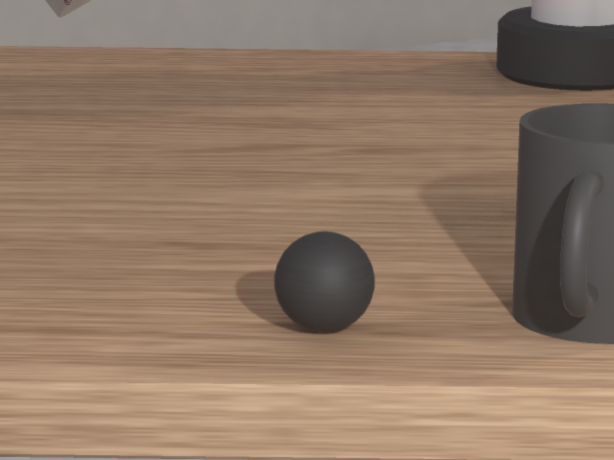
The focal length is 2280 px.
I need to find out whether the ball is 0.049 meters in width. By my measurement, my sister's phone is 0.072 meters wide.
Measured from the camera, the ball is 0.879 meters away.
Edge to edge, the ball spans 0.039 meters.
